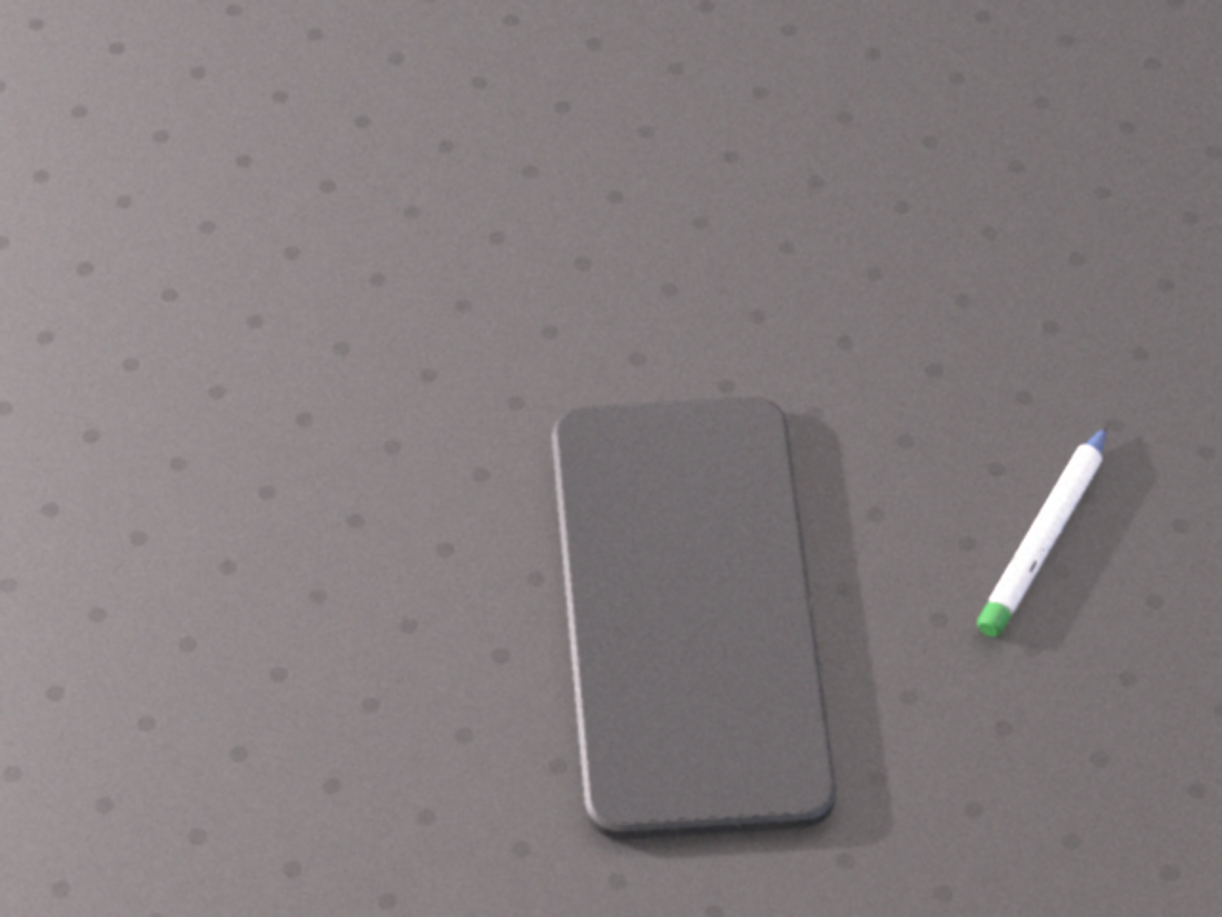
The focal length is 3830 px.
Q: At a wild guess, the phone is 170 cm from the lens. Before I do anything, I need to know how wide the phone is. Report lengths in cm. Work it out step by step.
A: Depth ≈ 119.6 cm
Endpoints: (570, 628), (810, 607)
Apparent span = √((810 − 570)² + (628 − 607)²) = 241 px
Physical span = depth × apparent span / focal length = 119.6 × 241 / 3830 = 7.5 cm
